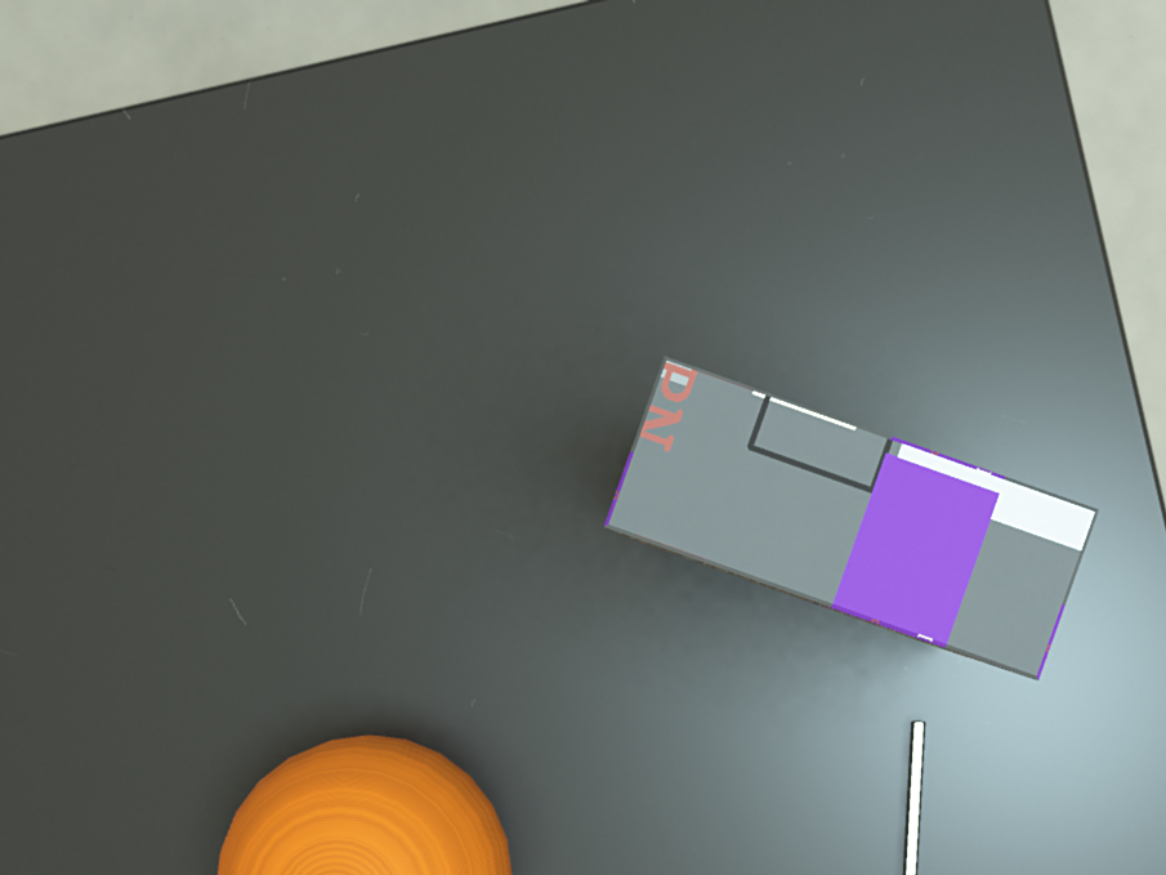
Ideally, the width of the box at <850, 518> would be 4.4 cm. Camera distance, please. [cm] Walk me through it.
Actual size ≈ 3.6 cm
Edges: (820, 604), (881, 433)
Apparent size = √((881 − 820)² + (604 − 433)²) = 182 px
Focal length ≈ 1700 px
Depth = focal length × actual size / apparent size = 1700 × 3.6 / 182 = 33.6 cm
